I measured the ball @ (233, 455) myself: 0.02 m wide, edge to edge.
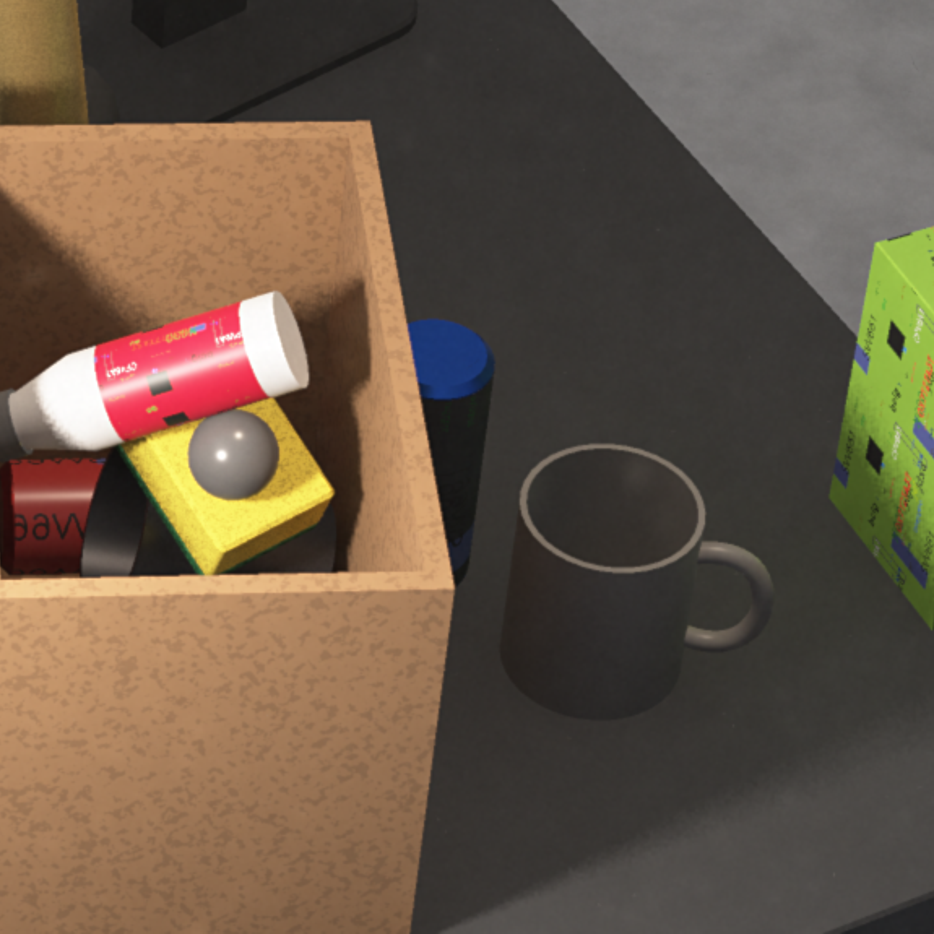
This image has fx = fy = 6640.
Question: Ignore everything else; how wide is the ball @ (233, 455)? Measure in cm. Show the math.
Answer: Physical span ~ 2.0 cm (as stated)
Answer: 2.0 cm
